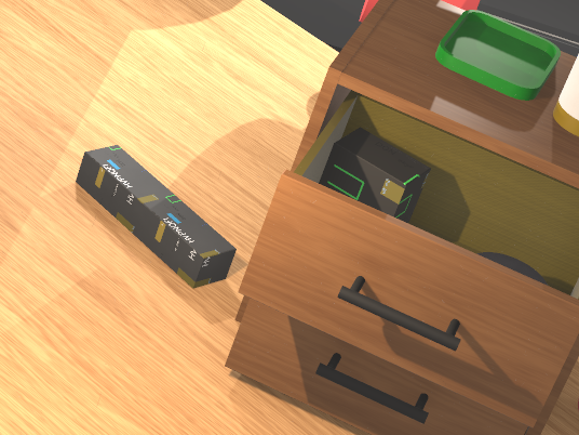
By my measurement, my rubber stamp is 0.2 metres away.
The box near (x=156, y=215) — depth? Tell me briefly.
The camera sees the box near (x=156, y=215) at a depth of 2.07 metres.
